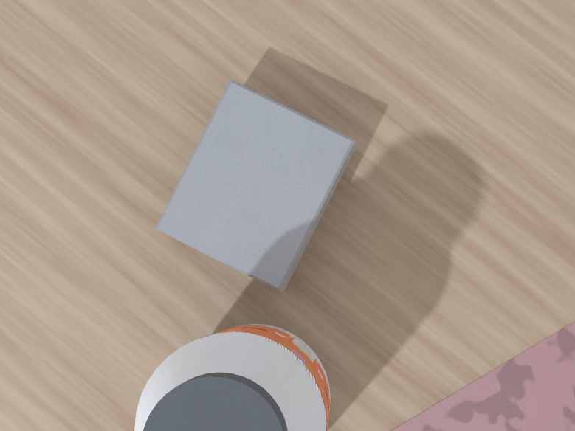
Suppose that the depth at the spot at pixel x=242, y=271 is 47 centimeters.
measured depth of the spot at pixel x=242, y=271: 47 centimeters
